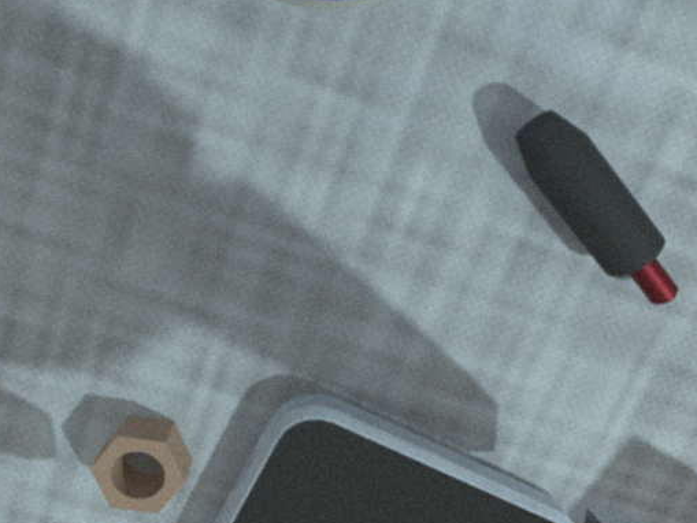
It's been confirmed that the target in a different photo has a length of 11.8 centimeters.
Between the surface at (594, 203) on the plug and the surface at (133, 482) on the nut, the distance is 10.3 centimeters.
